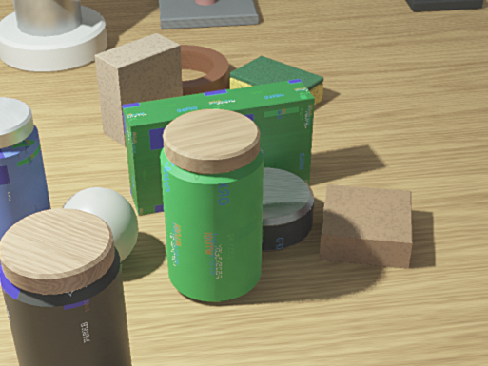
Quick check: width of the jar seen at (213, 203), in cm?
7.3

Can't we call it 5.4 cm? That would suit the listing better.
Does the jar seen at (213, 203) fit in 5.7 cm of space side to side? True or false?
false

